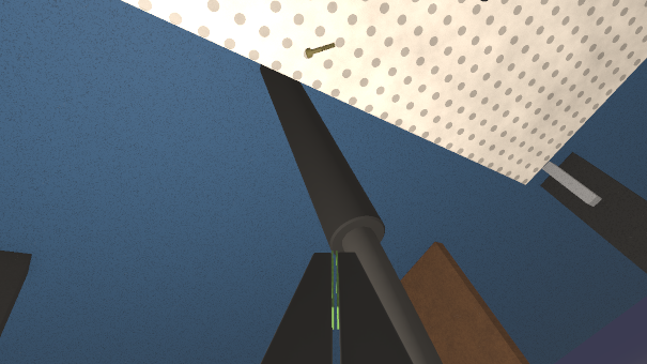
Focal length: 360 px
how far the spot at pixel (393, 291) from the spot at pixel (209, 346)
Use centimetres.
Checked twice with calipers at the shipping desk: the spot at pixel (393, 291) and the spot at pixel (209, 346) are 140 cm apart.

It comes to 140 cm.

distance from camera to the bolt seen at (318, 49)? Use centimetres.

29.3 cm from the camera.

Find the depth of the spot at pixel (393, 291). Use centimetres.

Depth: 34.9 cm.

